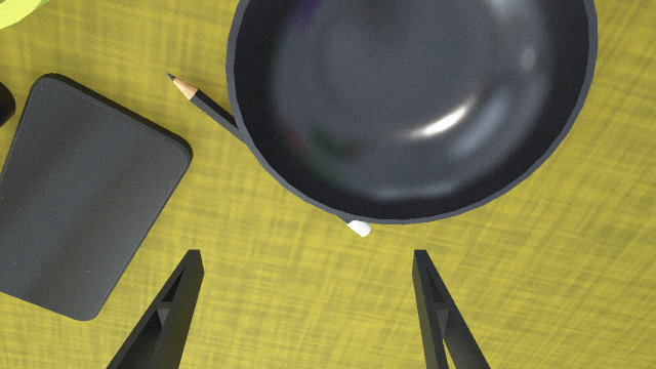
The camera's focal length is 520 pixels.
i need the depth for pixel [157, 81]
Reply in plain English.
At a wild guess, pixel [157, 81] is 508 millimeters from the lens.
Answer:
Close to 234 millimeters.
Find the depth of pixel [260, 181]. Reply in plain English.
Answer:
Roughly 267 millimeters.
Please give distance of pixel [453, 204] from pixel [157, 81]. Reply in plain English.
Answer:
approx 145 millimeters
